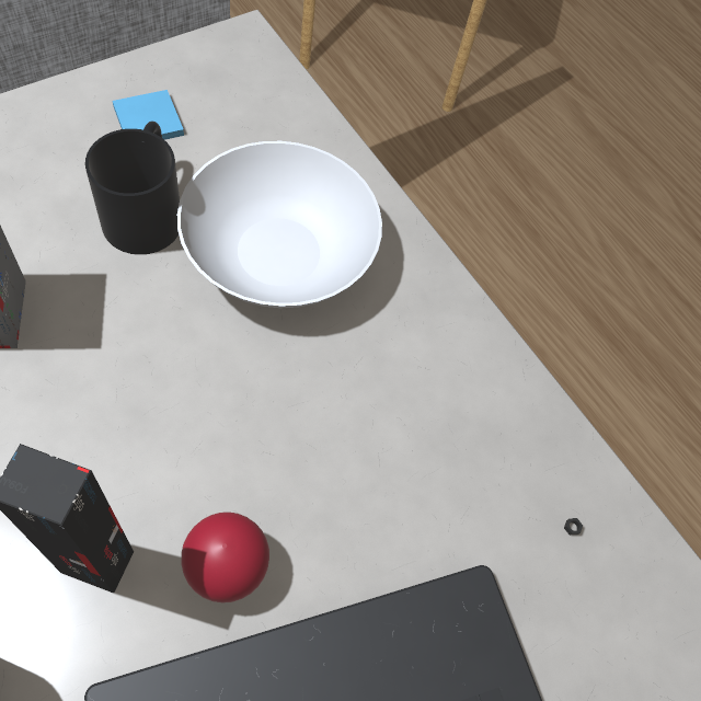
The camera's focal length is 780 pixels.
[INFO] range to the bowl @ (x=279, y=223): 78cm
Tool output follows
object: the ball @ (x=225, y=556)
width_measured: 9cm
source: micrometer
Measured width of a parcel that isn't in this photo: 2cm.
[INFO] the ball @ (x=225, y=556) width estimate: 9cm
